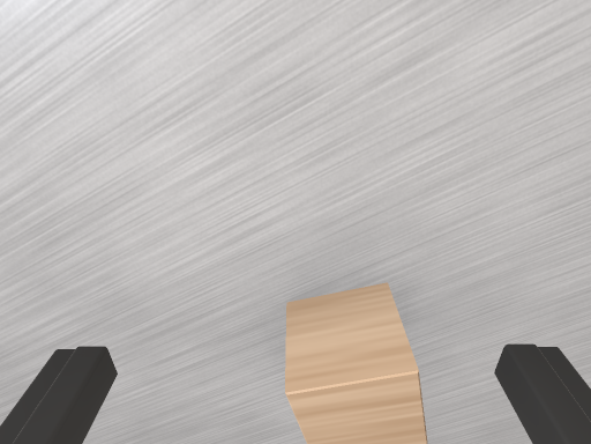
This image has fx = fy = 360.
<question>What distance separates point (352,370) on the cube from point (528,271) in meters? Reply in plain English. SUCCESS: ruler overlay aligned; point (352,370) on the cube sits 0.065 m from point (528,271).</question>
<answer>The stated value is 0.065 m.</answer>
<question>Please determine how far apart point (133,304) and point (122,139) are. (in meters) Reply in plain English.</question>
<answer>Straight line: 0.055 m.</answer>
